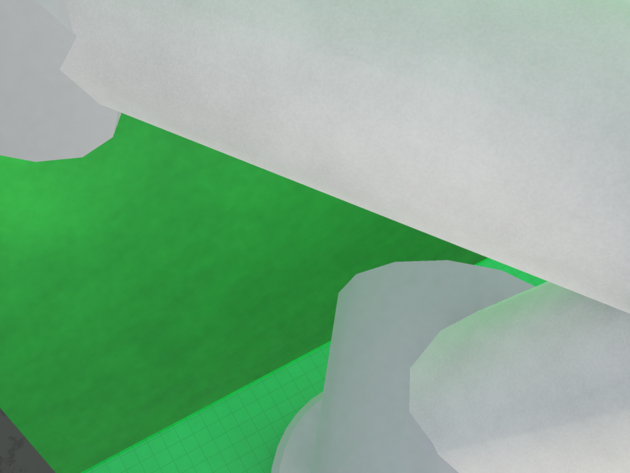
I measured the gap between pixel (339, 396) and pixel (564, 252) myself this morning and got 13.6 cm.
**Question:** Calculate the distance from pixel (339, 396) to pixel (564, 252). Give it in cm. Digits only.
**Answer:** 13.6

